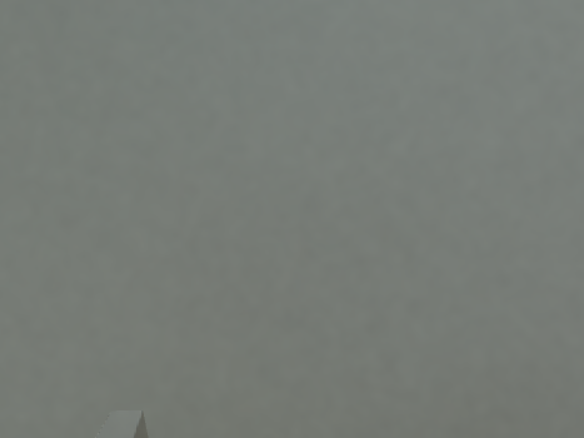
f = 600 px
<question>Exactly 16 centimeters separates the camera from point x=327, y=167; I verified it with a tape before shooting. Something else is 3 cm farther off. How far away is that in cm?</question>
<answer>19 cm.</answer>
